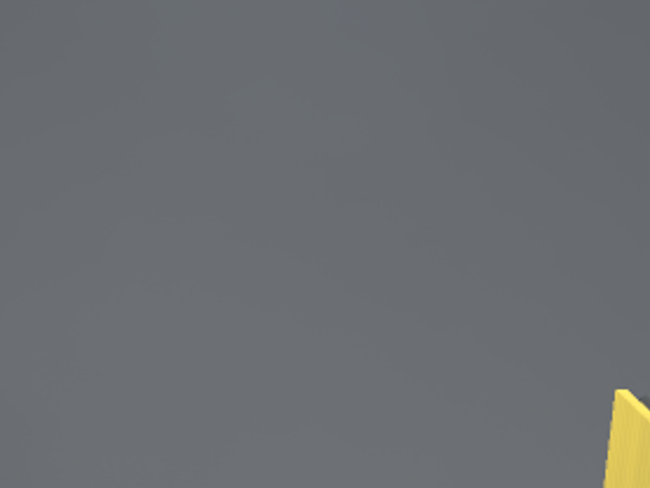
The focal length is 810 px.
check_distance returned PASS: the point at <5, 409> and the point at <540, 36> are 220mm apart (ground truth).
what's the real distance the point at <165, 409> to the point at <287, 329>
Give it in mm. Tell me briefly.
I get 35mm.
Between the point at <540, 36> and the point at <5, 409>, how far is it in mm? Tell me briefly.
Straight line: 220mm.
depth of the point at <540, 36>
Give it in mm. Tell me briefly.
292mm from the camera.
